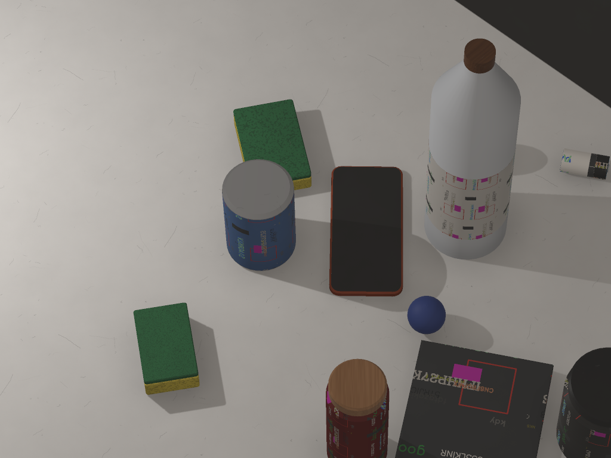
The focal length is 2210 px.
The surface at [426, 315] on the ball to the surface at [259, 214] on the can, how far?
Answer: 20 cm.
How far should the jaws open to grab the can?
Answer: 7 cm.
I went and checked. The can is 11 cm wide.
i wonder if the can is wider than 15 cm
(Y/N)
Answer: N.
